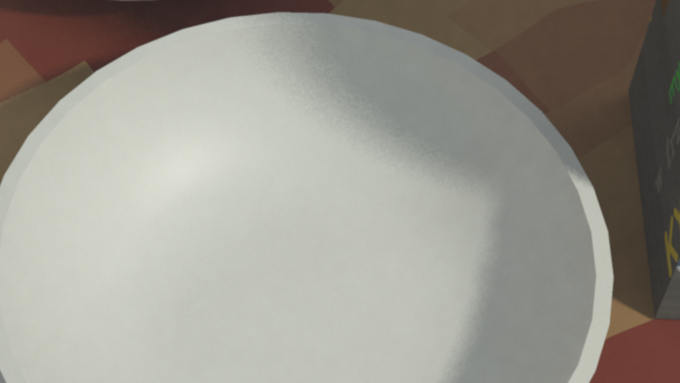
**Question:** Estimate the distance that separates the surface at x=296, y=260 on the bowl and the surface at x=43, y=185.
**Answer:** 2 inches

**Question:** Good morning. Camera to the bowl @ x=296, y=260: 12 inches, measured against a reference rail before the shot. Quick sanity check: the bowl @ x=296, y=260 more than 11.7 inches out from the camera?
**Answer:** yes

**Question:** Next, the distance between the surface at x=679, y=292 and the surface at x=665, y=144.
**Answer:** 1.2 inches

